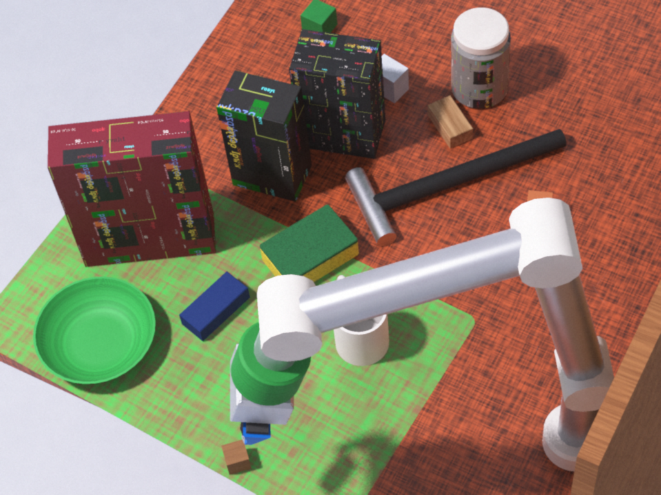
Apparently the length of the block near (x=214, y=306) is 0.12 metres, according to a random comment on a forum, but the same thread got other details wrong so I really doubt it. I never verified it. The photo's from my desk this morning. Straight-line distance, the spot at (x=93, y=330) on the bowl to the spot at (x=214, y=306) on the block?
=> Around 0.16 metres
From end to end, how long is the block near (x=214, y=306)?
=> Around 0.09 metres
